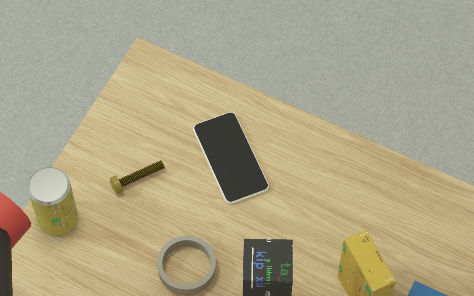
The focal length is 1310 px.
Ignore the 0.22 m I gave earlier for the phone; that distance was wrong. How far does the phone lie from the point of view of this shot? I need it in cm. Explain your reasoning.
Physical size ≈ 7.8 cm
Endpoints: (209, 167), (251, 148)
Size in the image = √((251 - 209)² + (167 - 148)²) = 46 px
Distance from the camera = focal length × physical size / size in the image = 1310 × 7.8 / 46 = 222.1 cm
